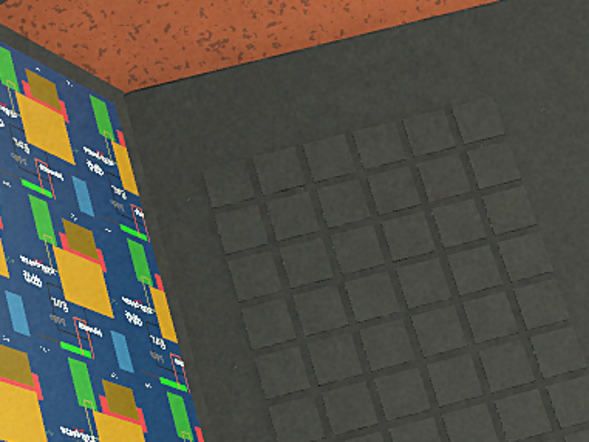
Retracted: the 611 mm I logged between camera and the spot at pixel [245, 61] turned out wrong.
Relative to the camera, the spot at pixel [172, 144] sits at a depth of 800 mm.
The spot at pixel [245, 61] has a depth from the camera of 827 mm.
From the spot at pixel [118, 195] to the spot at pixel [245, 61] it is 90 mm.
